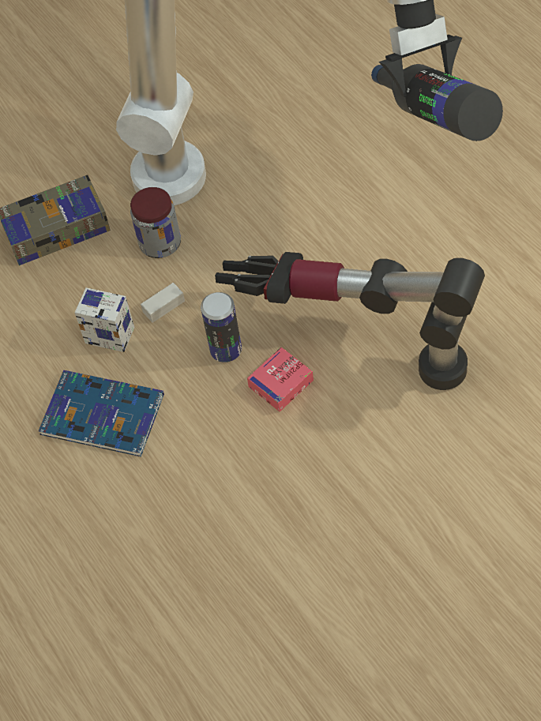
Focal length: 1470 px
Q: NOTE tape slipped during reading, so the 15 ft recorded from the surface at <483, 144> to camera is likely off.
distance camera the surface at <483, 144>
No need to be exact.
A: 9 ft
